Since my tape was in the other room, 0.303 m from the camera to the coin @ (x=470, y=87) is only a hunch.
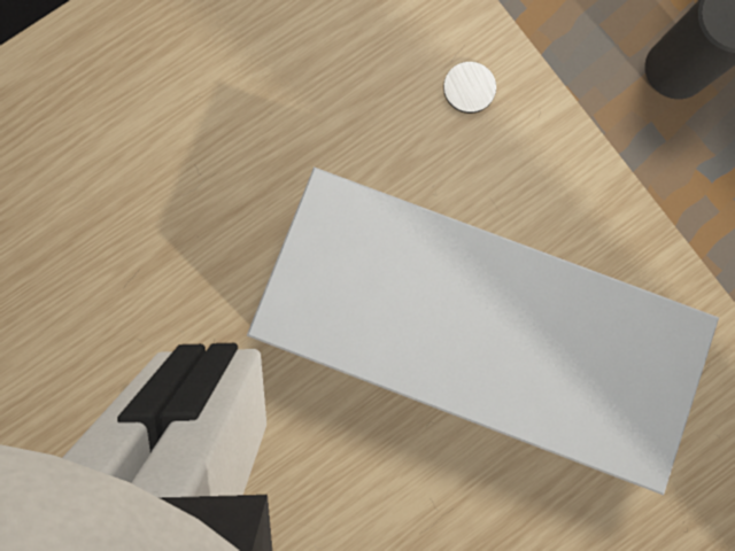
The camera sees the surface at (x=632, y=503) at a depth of 0.243 m.
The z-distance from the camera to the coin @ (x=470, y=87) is 0.26 m.
